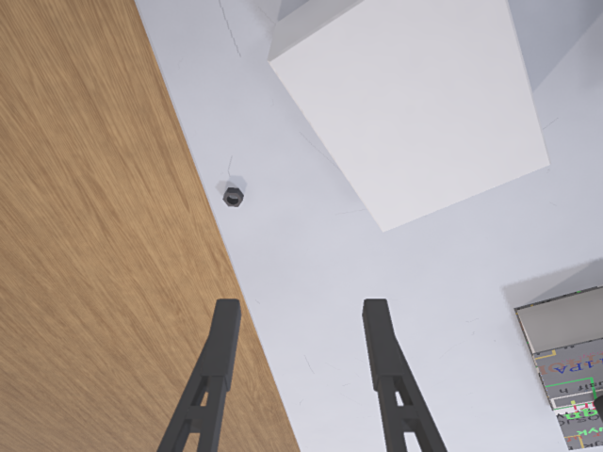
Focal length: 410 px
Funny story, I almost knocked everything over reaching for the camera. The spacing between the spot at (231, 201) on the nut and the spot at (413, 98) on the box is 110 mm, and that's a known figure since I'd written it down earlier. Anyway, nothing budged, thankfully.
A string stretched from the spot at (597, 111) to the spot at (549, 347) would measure 140 mm.
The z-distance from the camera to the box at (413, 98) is 131 mm.
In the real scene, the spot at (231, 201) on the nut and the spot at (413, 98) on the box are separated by 110 mm, point to point.
